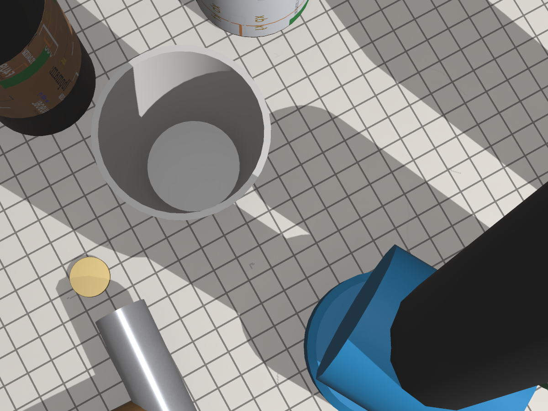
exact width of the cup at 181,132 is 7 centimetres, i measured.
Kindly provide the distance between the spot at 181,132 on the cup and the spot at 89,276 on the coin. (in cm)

roughly 8 centimetres

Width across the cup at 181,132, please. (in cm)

7 centimetres

